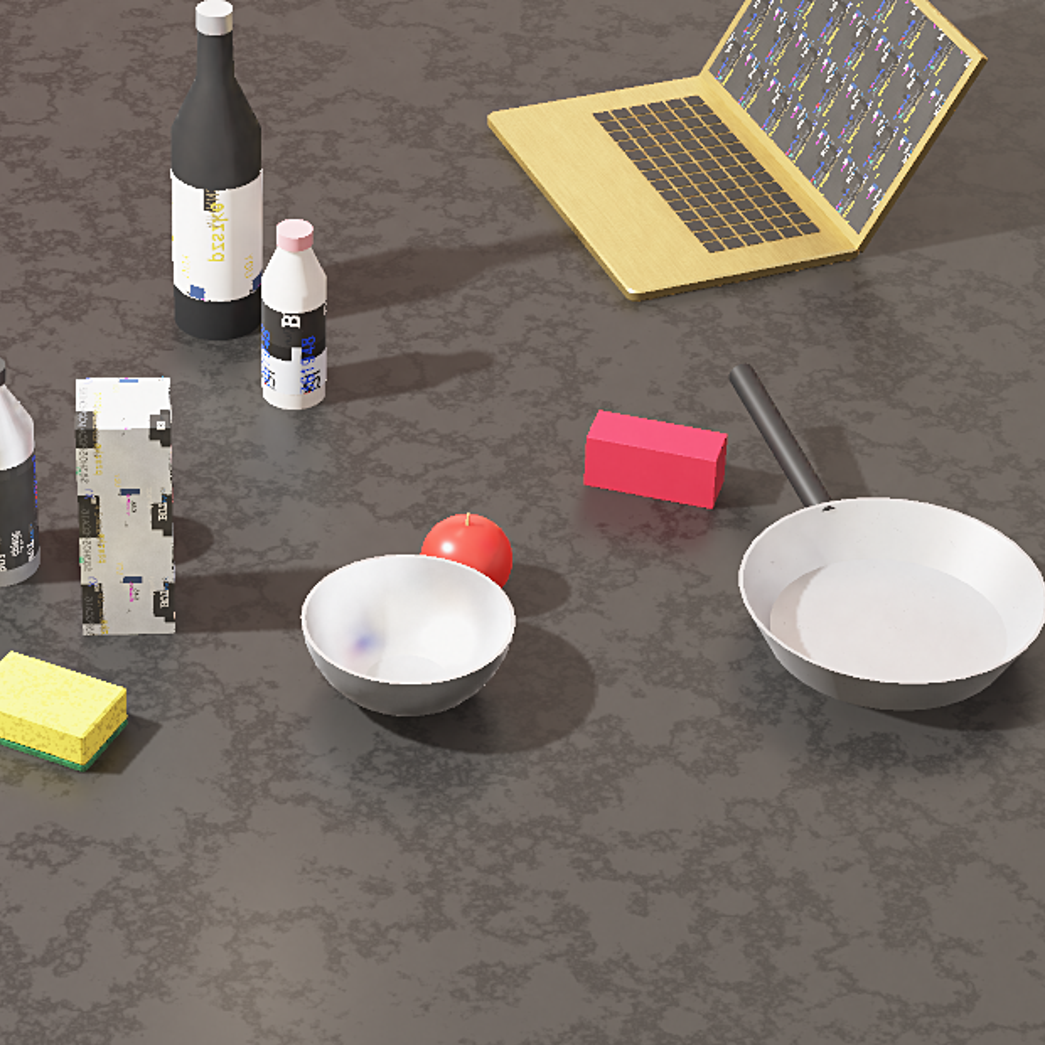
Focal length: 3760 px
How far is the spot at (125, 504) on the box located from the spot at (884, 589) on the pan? As the crow flies, the spot at (125, 504) on the box to the spot at (884, 589) on the pan is 0.61 meters.
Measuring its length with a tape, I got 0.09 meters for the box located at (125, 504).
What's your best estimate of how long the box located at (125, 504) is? The span of the box located at (125, 504) along its longest direction is 0.09 meters.
